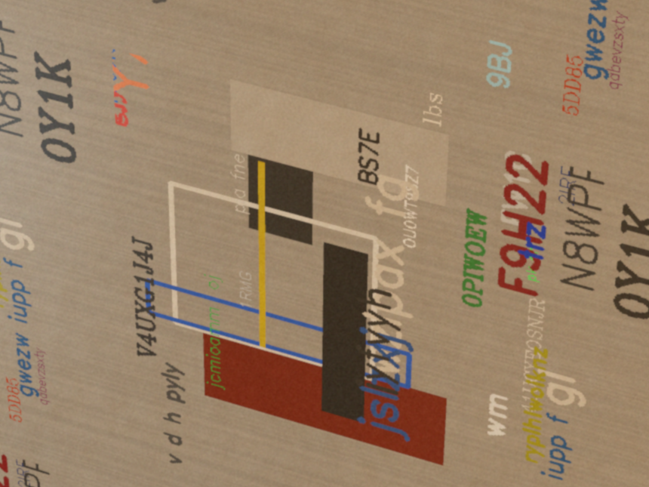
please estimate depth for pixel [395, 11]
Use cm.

The depth is 53.8 centimetres.

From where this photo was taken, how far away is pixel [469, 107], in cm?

Approximately 54.5 centimetres.

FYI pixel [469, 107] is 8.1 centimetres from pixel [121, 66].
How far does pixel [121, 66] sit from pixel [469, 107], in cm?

No need to estimate: it's 8.1 centimetres.

